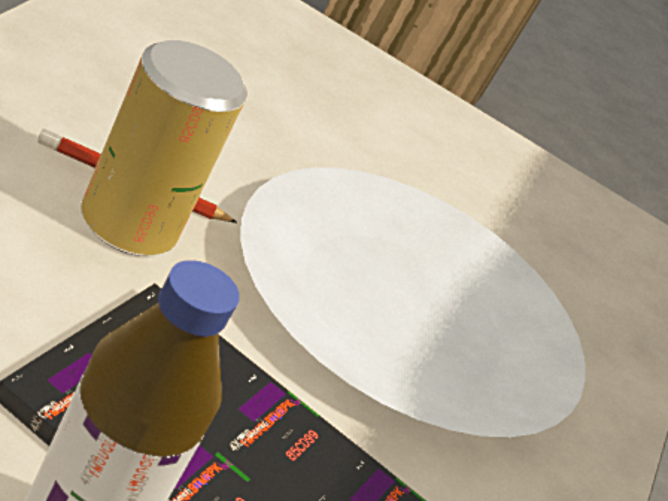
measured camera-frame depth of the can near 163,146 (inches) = 29.2
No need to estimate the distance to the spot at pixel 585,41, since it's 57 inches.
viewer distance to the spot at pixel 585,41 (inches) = 57
